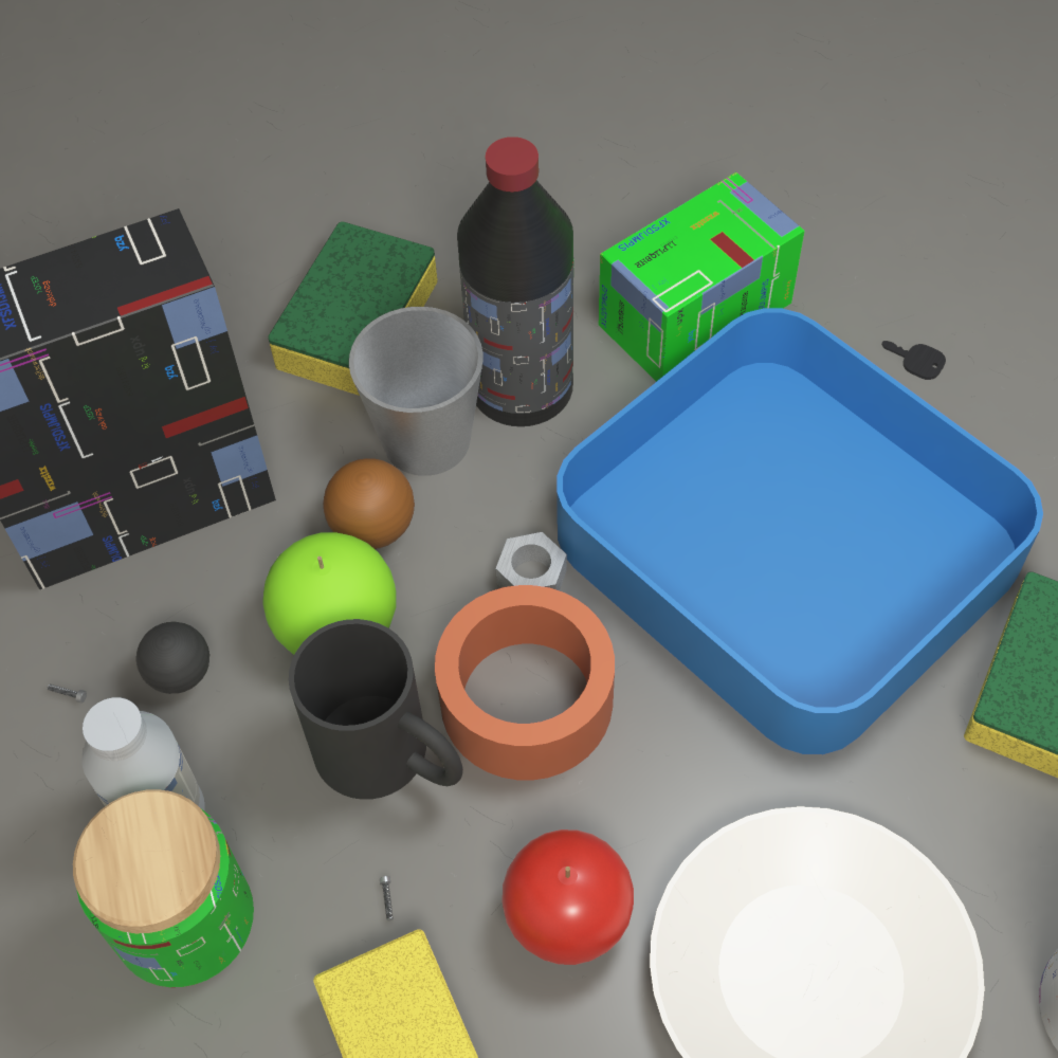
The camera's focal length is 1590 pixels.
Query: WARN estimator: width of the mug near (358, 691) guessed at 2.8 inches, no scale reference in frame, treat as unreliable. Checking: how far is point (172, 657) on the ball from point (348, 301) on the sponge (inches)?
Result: approximately 11.2 inches
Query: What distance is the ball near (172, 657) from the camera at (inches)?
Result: approximately 36.3 inches
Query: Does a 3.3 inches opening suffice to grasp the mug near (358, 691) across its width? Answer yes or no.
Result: yes
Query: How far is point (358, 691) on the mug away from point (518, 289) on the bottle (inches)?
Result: approximately 10.1 inches
